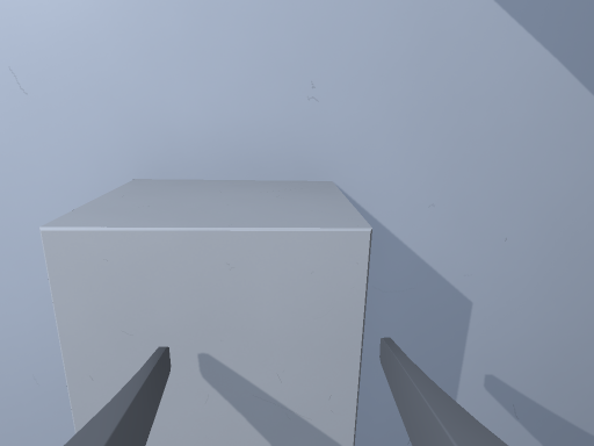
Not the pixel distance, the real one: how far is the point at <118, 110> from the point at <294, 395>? 15.6 cm.
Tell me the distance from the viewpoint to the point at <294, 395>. 14 cm.
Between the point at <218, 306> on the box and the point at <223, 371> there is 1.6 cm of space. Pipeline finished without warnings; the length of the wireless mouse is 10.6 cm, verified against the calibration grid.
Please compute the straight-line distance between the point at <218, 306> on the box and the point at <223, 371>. 1.6 cm.
